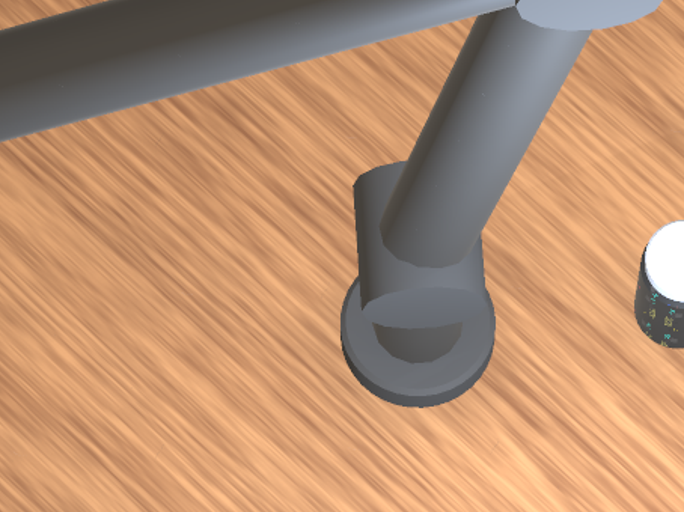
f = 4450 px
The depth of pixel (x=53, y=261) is 3.24 m.
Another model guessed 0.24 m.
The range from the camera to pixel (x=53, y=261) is 3.24 m.
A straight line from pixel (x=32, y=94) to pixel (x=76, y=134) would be 0.62 m long.
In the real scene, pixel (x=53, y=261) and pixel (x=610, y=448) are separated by 0.43 m, point to point.
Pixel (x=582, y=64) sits 3.29 m from the camera.
